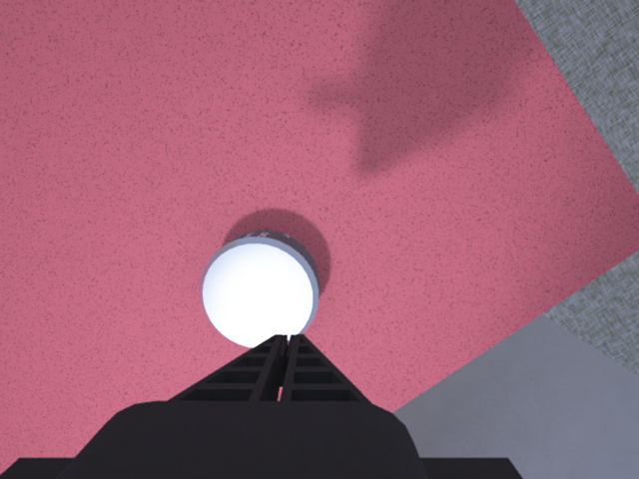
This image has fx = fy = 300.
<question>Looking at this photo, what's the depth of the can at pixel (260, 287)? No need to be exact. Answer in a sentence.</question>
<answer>The range from the camera to the can at pixel (260, 287) is 21 cm.</answer>
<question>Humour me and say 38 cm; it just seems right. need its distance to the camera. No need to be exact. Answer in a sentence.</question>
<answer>The distance from the camera to the can at pixel (260, 287) is 21 cm.</answer>
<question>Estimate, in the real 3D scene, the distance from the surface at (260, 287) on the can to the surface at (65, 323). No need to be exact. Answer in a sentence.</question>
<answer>Going straight from the surface at (260, 287) on the can to the surface at (65, 323) covers 19 cm.</answer>
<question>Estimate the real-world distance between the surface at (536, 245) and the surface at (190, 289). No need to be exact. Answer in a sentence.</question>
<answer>Between the surface at (536, 245) and the surface at (190, 289), the distance is 28 cm.</answer>
